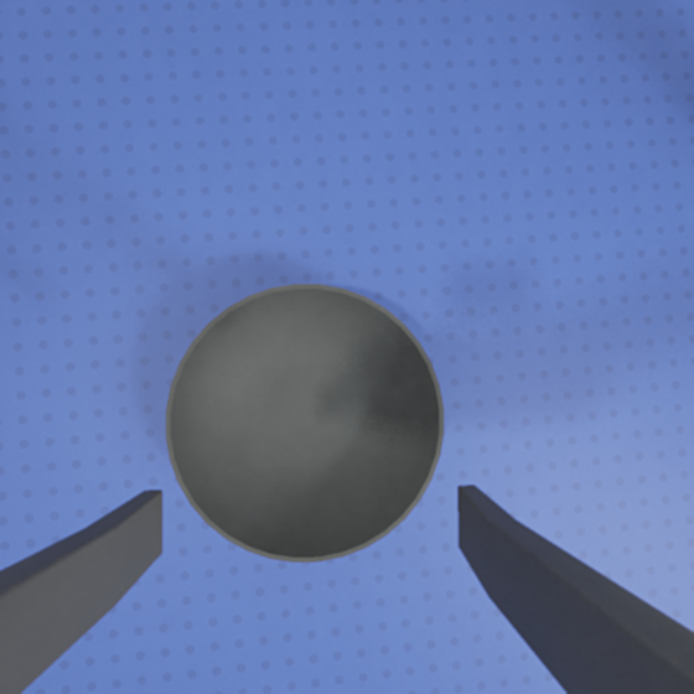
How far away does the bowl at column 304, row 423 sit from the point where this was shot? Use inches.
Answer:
9.7
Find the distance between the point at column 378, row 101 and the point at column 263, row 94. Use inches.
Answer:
3.4
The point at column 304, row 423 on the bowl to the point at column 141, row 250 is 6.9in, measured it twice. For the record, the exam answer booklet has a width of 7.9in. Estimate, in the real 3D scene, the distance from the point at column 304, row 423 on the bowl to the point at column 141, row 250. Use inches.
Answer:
6.9
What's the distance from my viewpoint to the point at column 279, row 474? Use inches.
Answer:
9.5
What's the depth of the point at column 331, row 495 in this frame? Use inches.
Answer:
9.4
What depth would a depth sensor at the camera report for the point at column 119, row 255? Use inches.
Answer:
9.7
